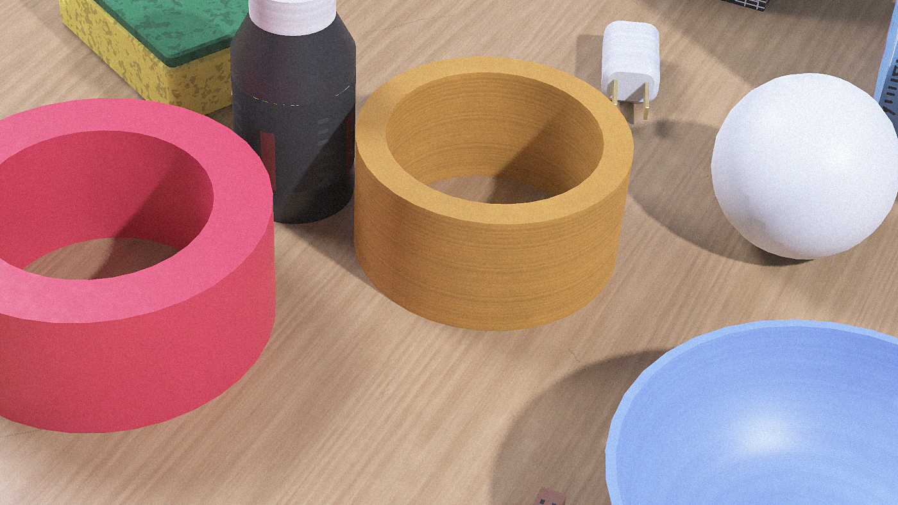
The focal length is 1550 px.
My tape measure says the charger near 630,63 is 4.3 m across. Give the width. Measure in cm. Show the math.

4.3 m can't be right, so I'll go by the picture.
Depth ≈ 62.8 cm
Endpoints: (601, 69), (659, 70)
Span in pixels = √((659 − 601)² + (70 − 69)²) = 58 px
Physical span = depth × span in pixels / focal length = 62.8 × 58 / 1550 = 2.3 cm
